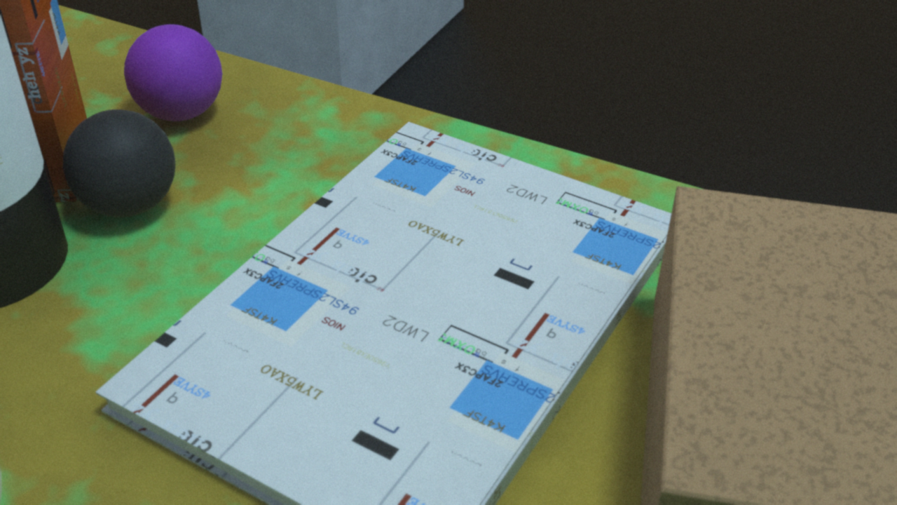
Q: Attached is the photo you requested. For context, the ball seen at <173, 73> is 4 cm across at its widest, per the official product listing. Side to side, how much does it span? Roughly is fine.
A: 4 cm
